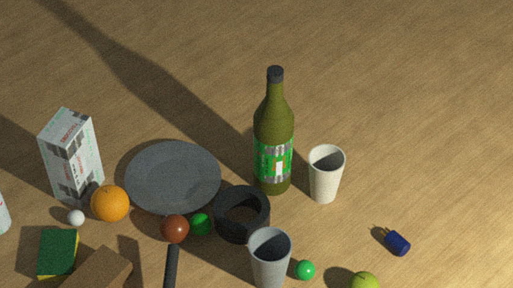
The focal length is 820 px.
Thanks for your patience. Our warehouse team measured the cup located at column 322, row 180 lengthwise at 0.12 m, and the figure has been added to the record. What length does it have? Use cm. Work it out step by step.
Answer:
Real size ~ 12.0 cm (your figure)
There's nothing to calculate: the length is 12.0 cm.
